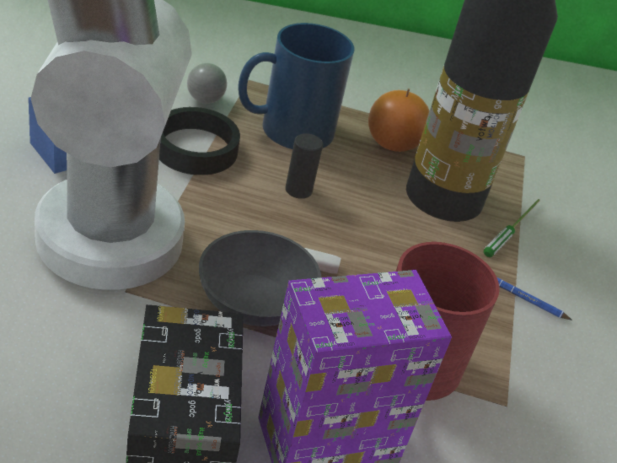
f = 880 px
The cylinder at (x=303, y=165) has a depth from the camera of 901mm.
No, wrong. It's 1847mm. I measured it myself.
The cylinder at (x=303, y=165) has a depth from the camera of 1847mm.
